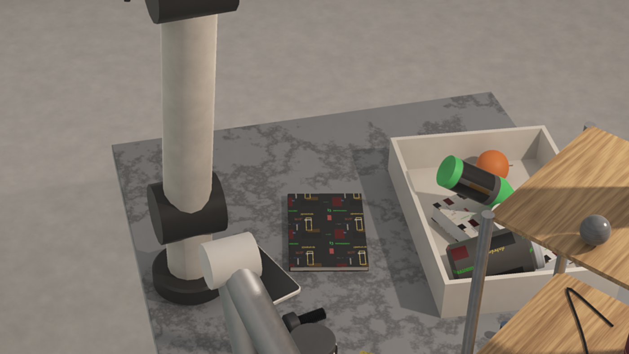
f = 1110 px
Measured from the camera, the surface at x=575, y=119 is 363.8 cm away.
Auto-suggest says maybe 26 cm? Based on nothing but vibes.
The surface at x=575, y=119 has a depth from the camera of 363.8 cm.
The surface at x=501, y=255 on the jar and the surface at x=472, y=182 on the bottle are 16 cm apart.
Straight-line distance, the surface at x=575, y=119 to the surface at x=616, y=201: 243.9 cm.
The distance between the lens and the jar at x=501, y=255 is 178.5 cm.
